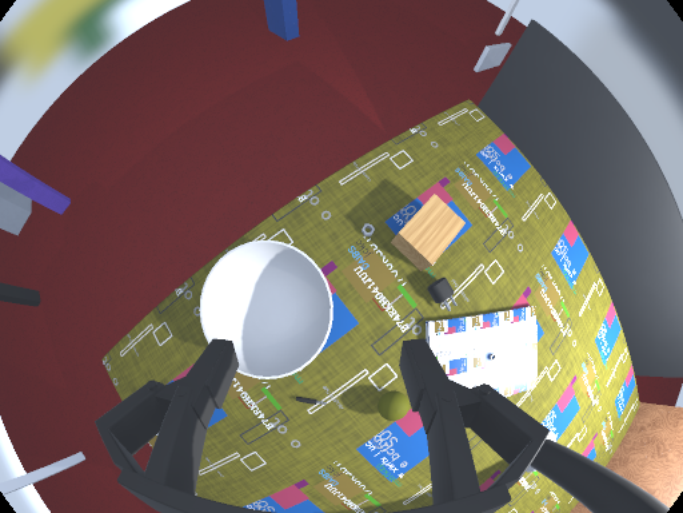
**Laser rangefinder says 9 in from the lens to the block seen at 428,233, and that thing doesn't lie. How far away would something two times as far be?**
Going by the figure you gave, it's 18 in.

